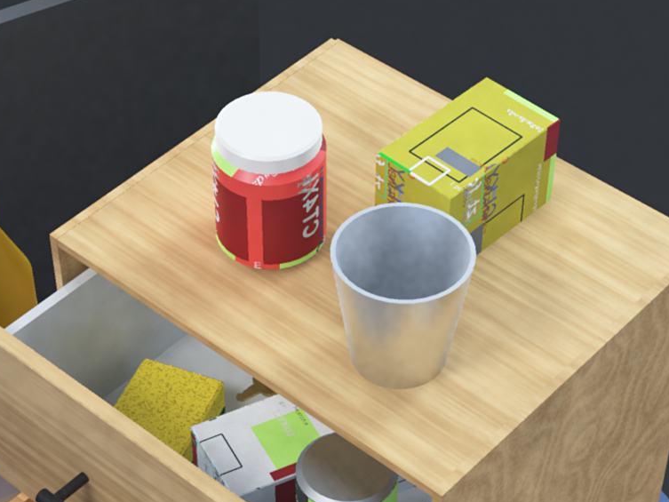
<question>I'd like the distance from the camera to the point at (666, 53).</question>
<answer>About 129.8 inches from the camera.</answer>
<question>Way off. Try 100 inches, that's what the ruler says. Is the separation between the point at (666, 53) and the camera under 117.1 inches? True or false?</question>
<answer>True.</answer>
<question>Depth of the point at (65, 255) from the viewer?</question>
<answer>That's 39.5 inches.</answer>
